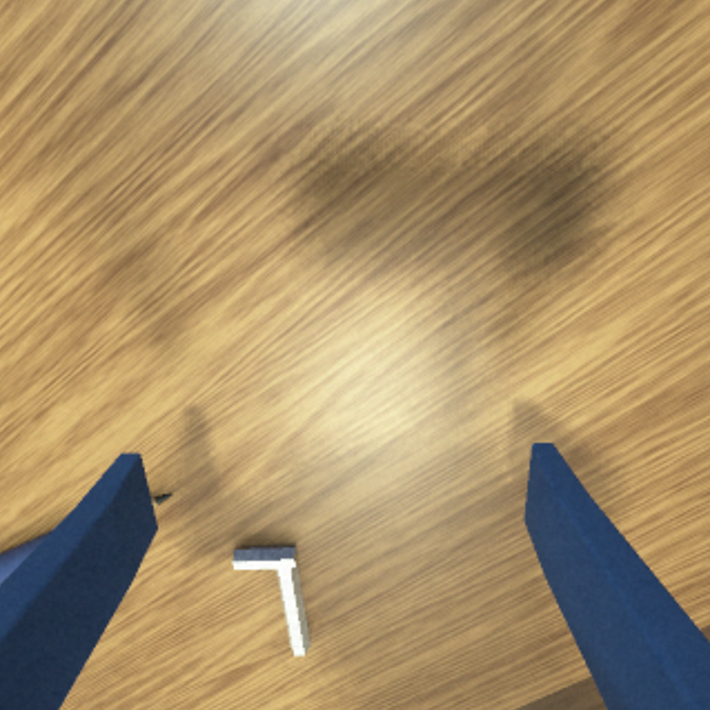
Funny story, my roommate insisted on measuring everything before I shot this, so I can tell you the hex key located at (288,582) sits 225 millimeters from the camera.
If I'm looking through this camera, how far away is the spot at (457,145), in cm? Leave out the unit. 14.8
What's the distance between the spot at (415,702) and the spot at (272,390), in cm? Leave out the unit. 18.7
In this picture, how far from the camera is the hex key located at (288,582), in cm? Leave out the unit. 22.5
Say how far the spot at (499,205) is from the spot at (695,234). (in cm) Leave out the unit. 6
